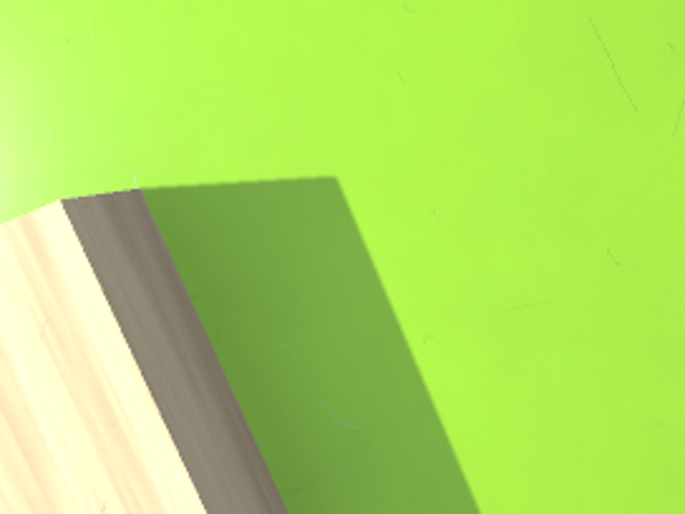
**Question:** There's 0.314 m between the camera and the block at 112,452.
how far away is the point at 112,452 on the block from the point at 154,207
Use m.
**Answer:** 0.106 m

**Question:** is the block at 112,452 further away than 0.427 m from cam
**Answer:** No

